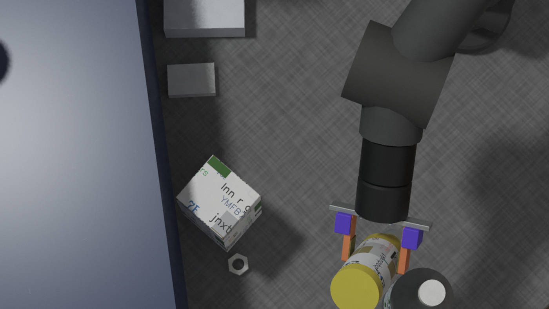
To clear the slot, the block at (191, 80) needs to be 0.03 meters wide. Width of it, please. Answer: Roughly 0.04 meters.
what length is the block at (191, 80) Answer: Roughly 0.06 meters.
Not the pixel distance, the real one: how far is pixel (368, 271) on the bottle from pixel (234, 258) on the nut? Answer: Roughly 0.42 meters.
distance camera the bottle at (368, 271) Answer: Roughly 1.7 meters.
